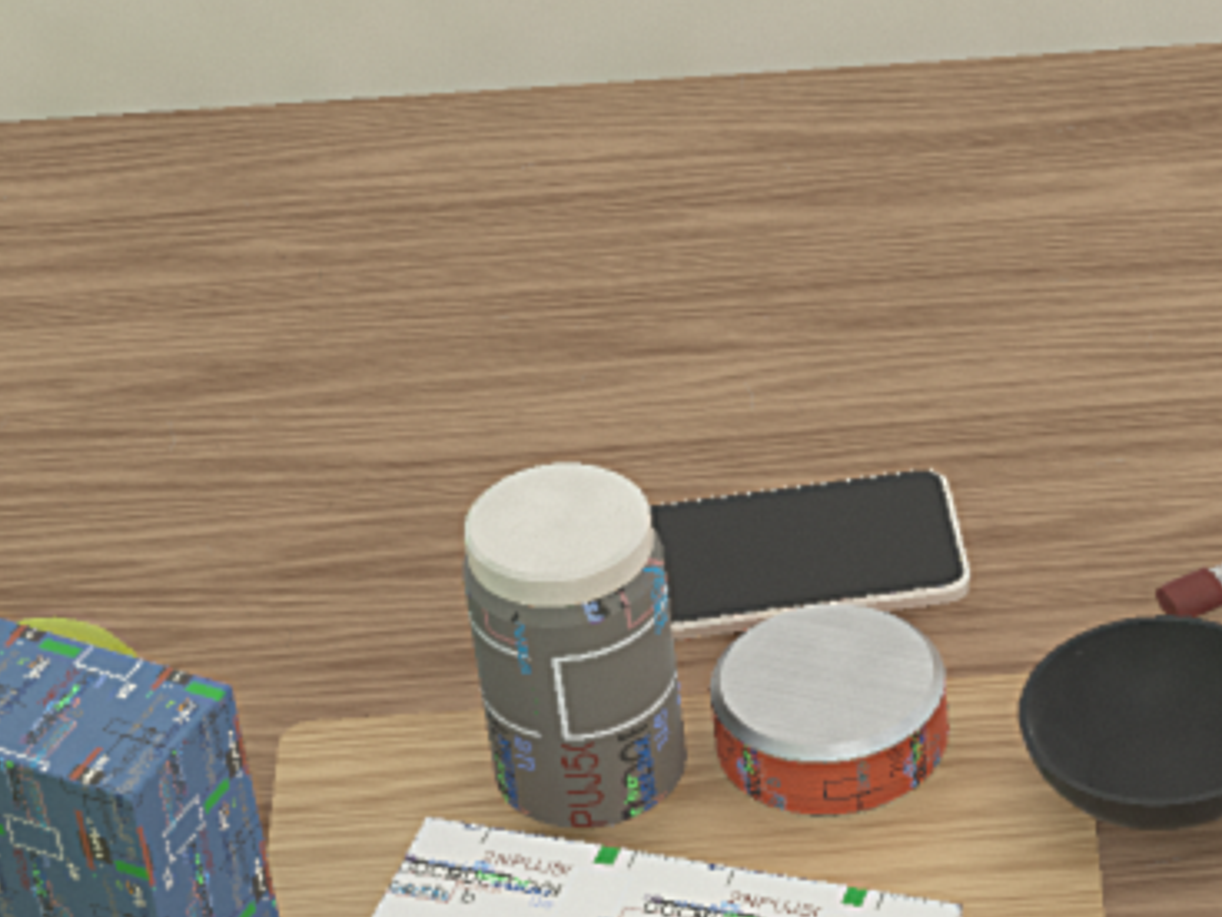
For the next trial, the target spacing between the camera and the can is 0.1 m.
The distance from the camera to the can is 1.65 m.
